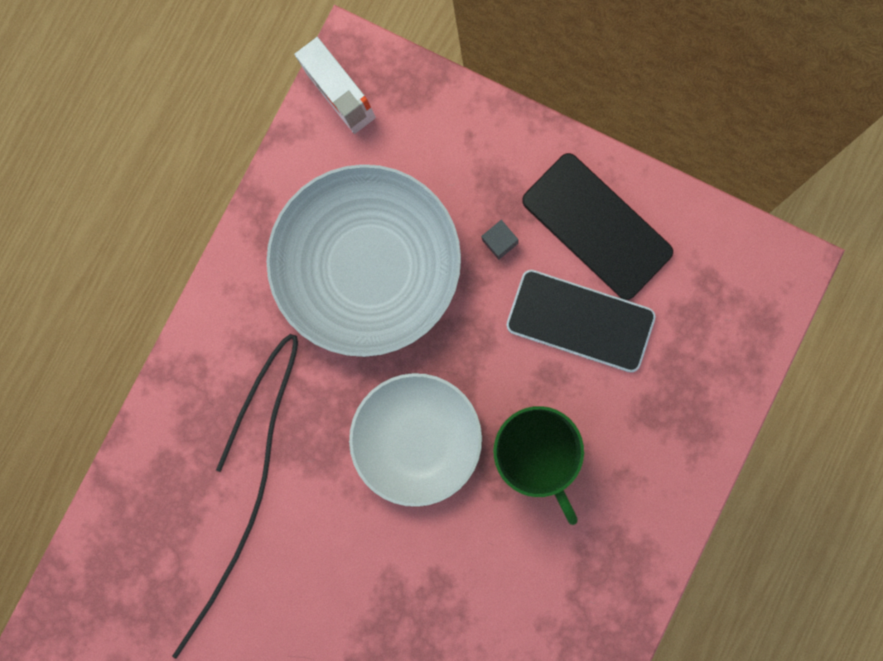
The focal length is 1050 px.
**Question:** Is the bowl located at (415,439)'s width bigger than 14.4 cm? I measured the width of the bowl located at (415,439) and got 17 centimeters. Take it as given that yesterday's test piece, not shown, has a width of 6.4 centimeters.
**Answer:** Yes.

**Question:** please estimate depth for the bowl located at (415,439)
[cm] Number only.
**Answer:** 138.3

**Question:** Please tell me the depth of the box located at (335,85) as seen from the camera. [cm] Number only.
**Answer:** 134.9

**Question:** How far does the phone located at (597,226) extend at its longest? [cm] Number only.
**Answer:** 20.2

